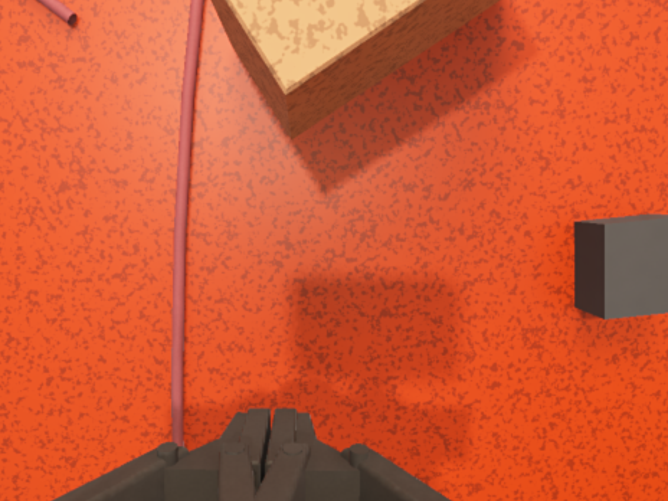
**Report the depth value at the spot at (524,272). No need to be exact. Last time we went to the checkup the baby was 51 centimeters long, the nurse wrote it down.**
20 centimeters

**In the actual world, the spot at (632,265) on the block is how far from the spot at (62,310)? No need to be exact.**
23 centimeters

